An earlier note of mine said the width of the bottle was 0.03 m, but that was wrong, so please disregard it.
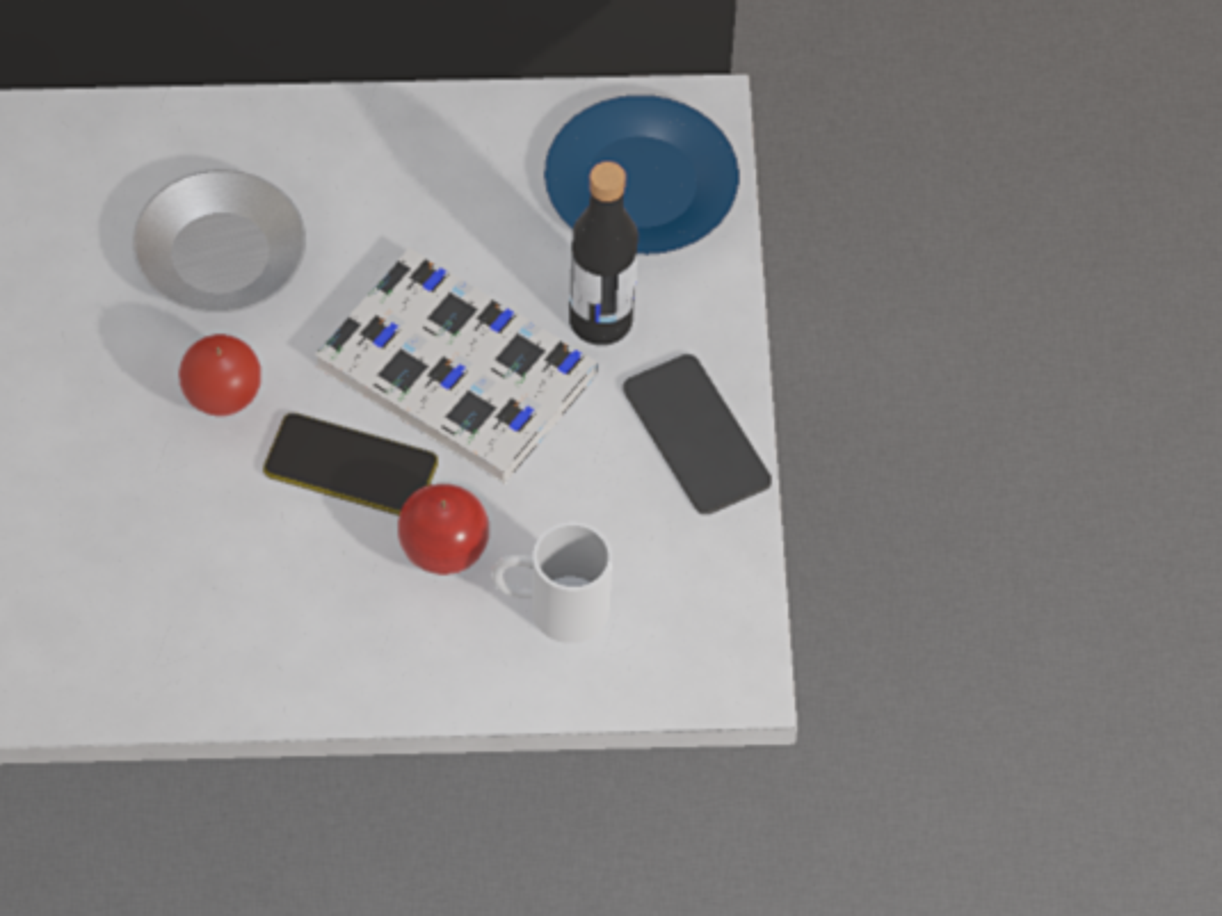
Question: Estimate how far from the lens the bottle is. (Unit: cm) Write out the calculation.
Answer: Physical size ≈ 5.8 cm
Edges: (571, 253), (635, 255)
Size in the image = sqrt((635 - 571)^2 + (255 - 253)^2) = 64 px
Focal length ≈ 5020 px
Depth = focal length * physical size / size in the image = 5020 * 5.8 / 64 = 454.9 cm
